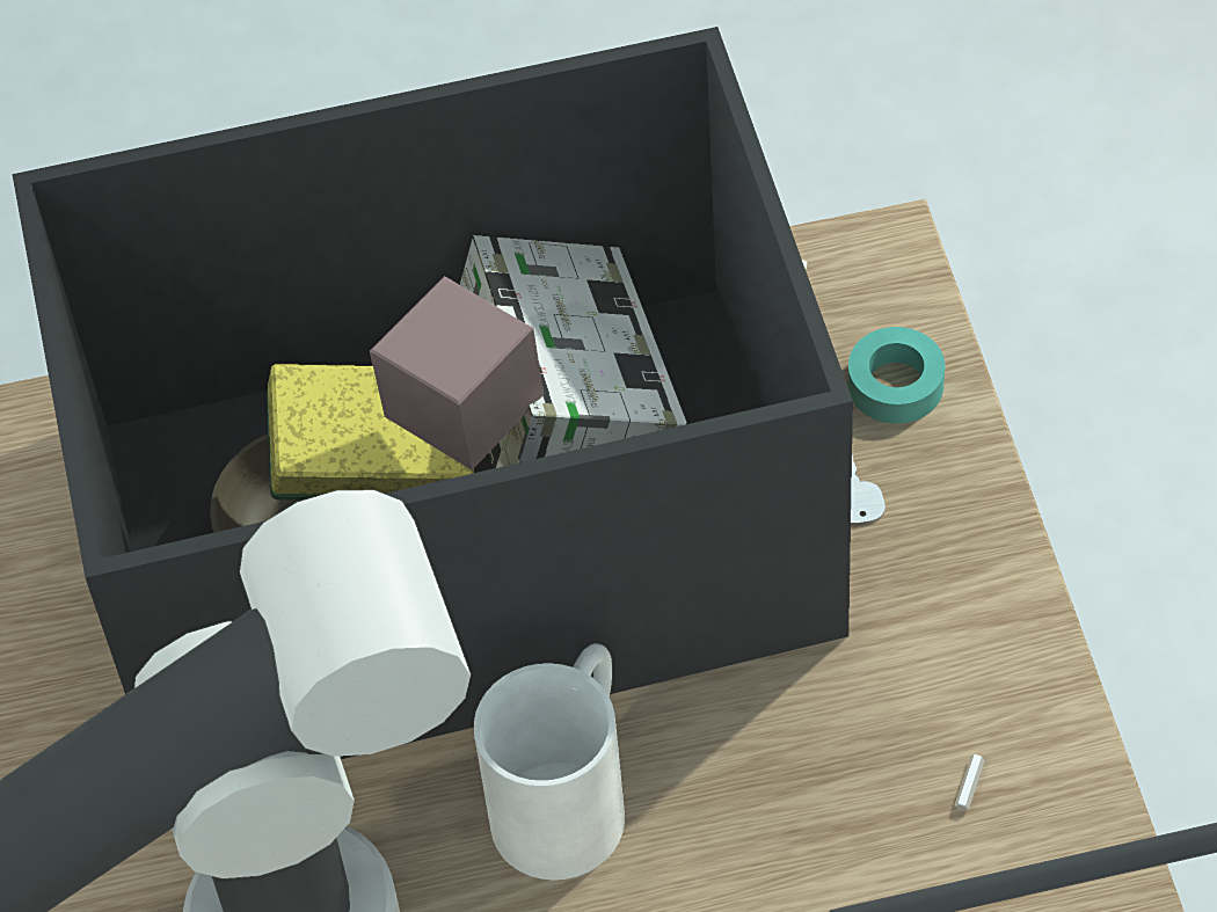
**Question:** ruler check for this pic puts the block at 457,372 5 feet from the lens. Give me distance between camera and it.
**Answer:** 5 feet

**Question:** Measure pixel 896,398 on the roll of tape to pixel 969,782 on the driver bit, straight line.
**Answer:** 0.8 feet

